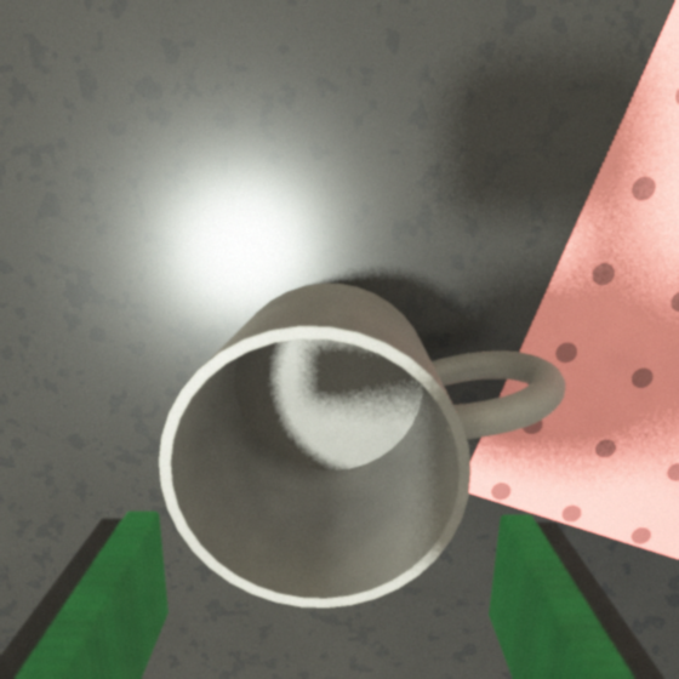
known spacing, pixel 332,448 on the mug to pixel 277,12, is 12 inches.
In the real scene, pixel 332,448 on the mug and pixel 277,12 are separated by 12 inches, point to point.
